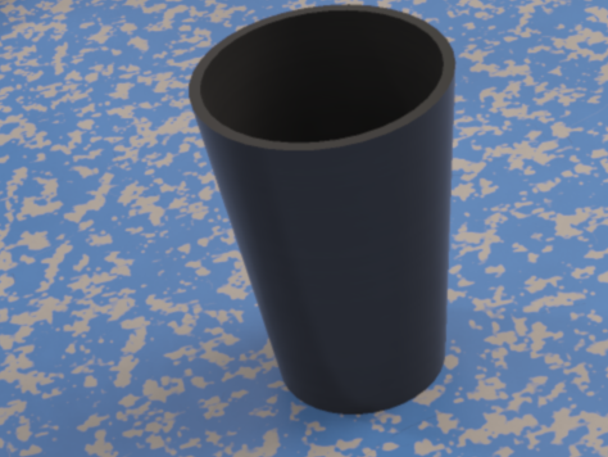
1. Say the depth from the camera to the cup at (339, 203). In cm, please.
Around 43.3 centimeters.
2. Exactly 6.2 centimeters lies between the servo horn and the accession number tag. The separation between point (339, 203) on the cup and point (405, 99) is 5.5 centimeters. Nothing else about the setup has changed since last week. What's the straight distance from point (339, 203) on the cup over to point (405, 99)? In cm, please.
According to the information above, 5.5 centimeters.
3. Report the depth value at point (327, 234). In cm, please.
43.9 centimeters.
